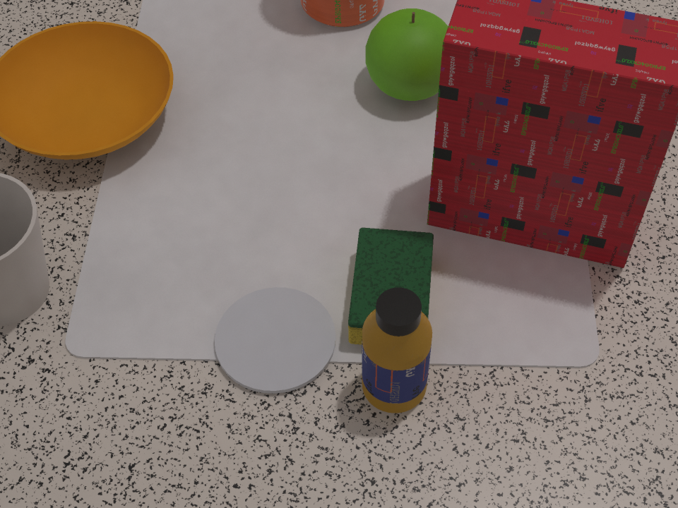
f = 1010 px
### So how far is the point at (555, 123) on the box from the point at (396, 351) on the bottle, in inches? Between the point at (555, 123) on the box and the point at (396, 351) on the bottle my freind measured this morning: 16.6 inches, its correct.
16.6 inches.

